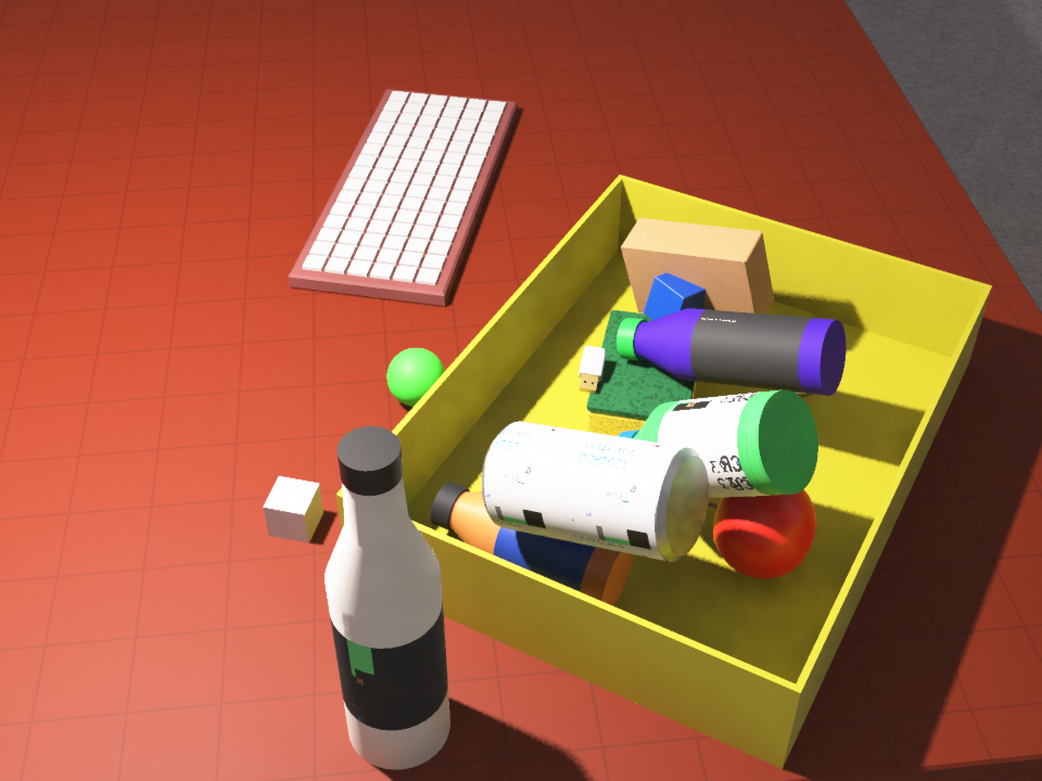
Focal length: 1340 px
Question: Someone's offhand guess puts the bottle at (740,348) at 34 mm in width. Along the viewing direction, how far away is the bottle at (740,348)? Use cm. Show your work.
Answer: Real size ≈ 5.0 cm
Edges: (727, 385), (735, 311)
Apparent size = √((735 - 727)² + (385 - 311)²) = 74 px
Distance = focal length · real size / apparent size = 1340 · 5.0 / 74 = 90.5 cm
